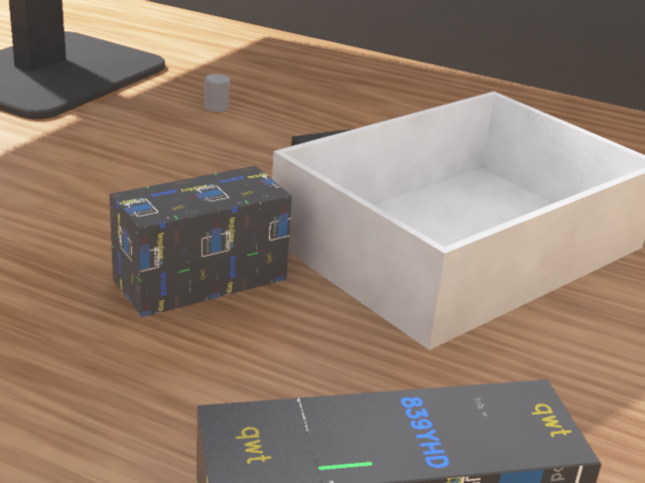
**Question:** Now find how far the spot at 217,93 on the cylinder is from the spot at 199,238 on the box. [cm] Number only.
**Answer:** 37

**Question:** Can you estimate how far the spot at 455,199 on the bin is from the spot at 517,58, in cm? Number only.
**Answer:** 50

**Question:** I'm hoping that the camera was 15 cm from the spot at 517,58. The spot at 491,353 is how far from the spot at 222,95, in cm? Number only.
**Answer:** 46

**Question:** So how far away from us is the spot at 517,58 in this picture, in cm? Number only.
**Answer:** 131

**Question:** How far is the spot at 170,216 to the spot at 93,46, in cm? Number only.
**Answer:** 55

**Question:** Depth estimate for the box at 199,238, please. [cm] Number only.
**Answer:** 68

